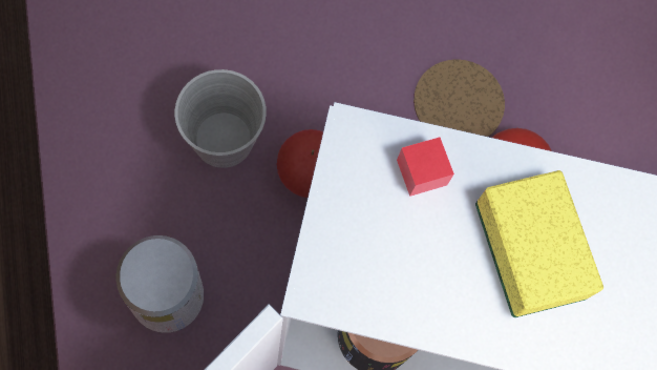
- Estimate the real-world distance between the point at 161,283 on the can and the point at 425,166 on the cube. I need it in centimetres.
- Just about 30.8 cm.
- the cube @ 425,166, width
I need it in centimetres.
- Looks like 3.3 cm.
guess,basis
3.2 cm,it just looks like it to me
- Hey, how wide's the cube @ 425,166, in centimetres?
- Maybe 3.3 cm.
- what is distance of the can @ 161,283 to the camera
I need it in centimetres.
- Maybe 91.5 cm.
